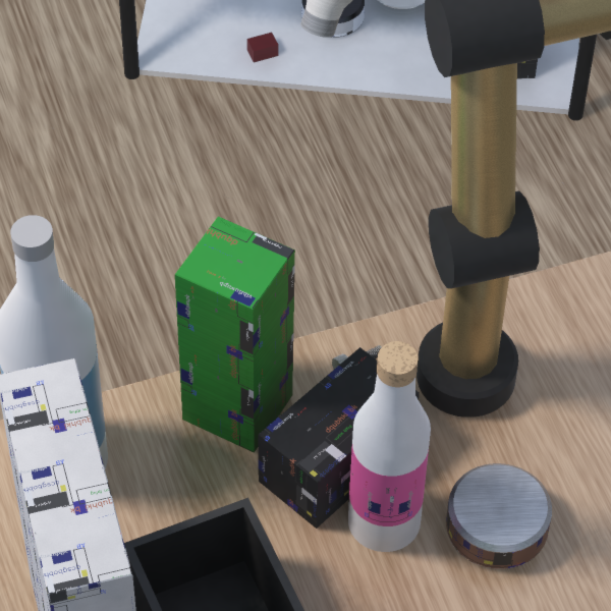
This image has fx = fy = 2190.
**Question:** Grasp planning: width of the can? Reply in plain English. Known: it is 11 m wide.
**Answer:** That 11 m doesn't fit this picture. I'd estimate 0.08 m.

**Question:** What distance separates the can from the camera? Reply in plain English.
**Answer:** Roughly 1.78 m from the viewpoint.

